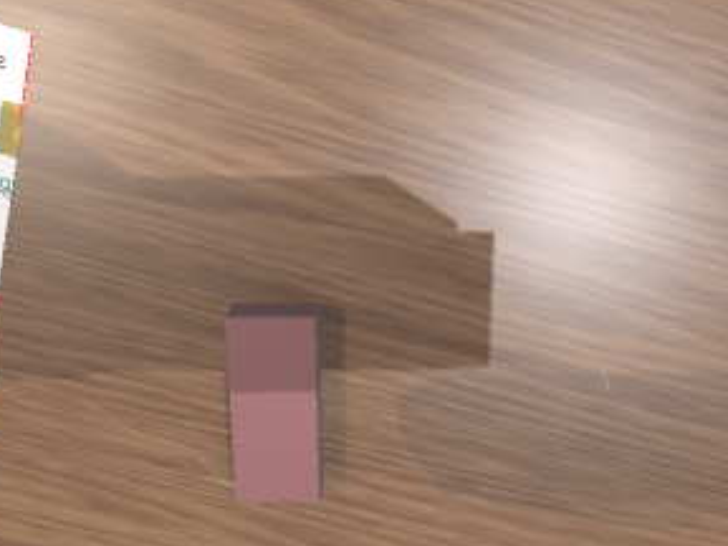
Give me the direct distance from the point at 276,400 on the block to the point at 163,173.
~7.4 cm
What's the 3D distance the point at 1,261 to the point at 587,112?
~17.9 cm
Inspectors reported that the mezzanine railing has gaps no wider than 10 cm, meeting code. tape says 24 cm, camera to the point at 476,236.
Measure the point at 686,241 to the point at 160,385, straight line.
~16.6 cm
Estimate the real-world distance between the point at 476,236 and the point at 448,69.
~4.7 cm
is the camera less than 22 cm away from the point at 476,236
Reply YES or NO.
NO
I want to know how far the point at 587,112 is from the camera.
~23 cm
